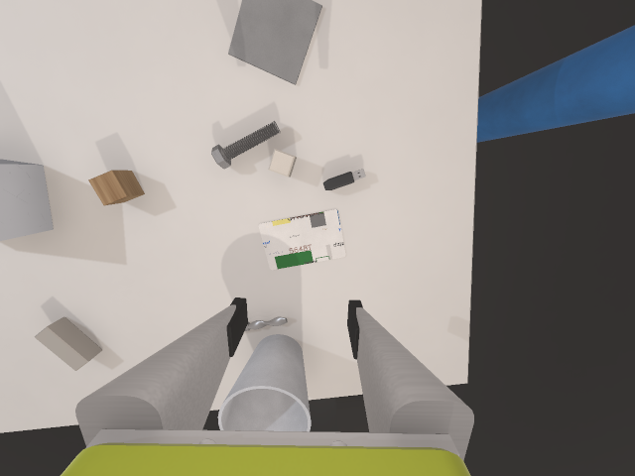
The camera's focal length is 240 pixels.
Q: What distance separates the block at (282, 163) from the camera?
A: 21.8 centimeters, roughly.
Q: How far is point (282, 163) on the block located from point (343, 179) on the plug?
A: I get 6 centimeters.
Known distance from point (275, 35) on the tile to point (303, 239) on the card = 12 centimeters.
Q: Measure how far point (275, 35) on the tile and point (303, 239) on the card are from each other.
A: That's given as 12 centimeters.
